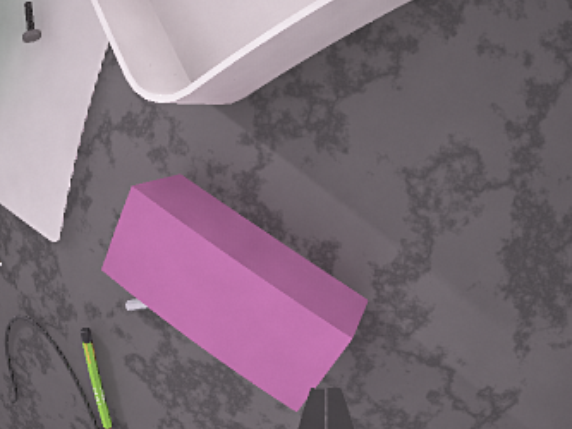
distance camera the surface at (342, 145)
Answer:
Roughly 9.3 inches.
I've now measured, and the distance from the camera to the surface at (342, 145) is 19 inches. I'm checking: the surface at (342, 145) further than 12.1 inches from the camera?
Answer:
yes
